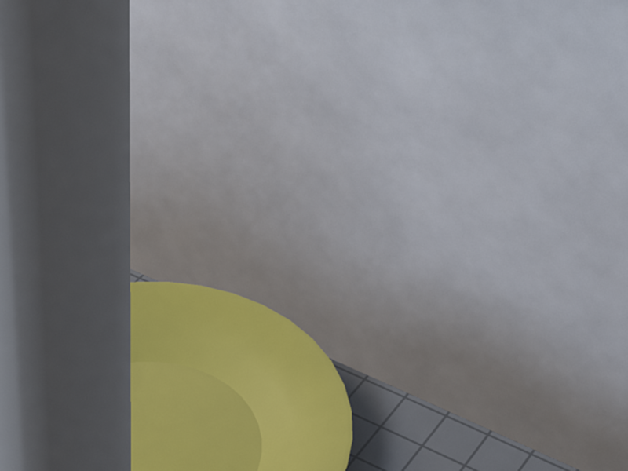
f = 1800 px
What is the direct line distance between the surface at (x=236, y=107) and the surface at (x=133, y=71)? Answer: It's about 9.5 centimeters.
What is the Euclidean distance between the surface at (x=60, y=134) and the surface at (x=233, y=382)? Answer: It comes to 66.5 centimeters.
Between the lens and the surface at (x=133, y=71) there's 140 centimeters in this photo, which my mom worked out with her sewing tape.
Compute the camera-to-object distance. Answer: Depth: 140 centimeters.
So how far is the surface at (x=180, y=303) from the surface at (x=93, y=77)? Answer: 71.1 centimeters
